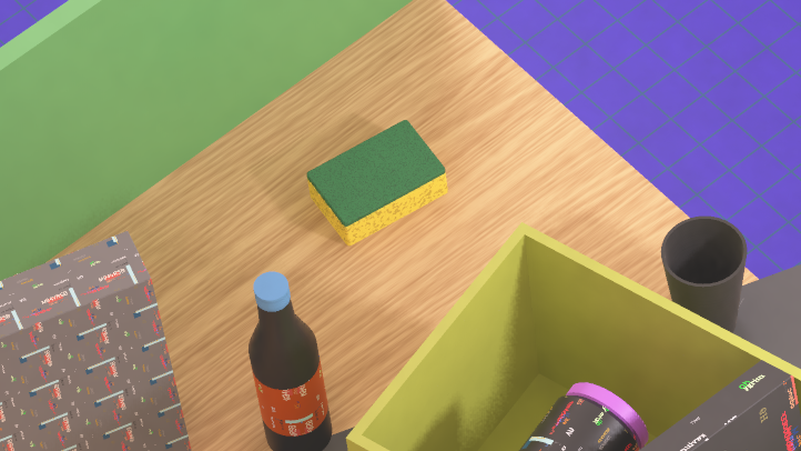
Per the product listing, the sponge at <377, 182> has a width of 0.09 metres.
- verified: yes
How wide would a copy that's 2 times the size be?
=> 0.18 metres
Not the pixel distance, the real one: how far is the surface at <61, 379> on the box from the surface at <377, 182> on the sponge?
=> 0.47 metres
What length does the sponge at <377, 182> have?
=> 0.13 metres
